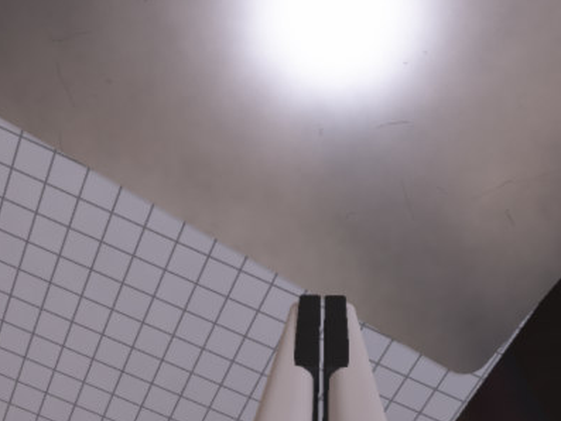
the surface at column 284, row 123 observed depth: 27.9 centimeters
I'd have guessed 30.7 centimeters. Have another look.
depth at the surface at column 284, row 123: 27.9 centimeters
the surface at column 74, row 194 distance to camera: 31.2 centimeters
